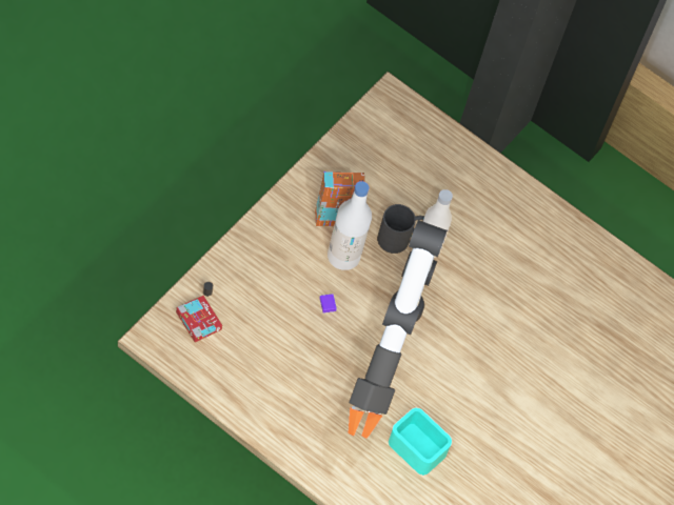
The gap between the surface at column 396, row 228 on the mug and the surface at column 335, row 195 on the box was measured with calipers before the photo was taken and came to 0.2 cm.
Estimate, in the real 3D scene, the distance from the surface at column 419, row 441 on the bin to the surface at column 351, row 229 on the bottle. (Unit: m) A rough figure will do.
0.5 meters.
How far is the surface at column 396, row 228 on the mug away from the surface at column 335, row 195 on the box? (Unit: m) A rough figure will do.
0.2 cm can't be right. It looks like about 0.2 meters.
